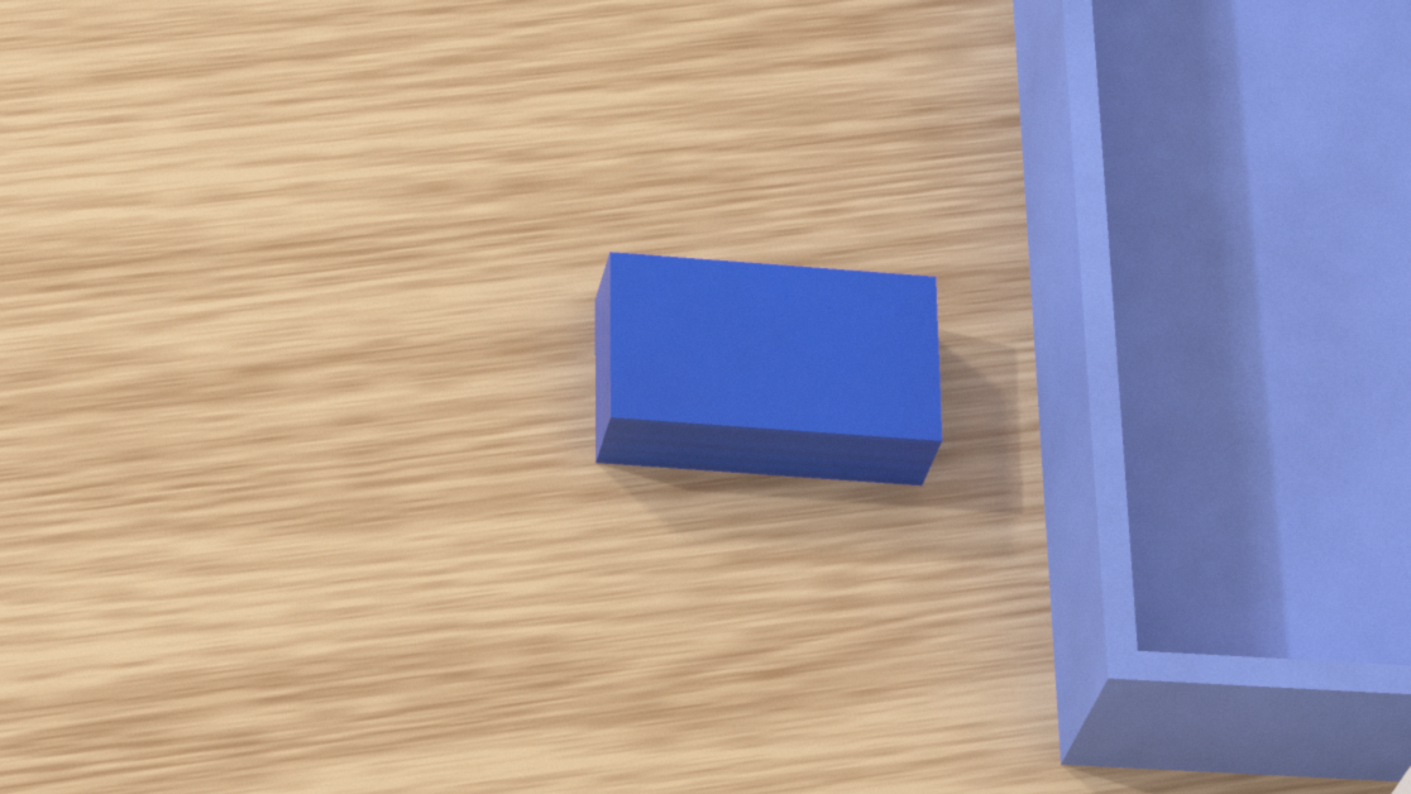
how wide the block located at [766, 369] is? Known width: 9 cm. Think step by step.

Real span = 9.0 cm (given)
Answer: 9.0 cm
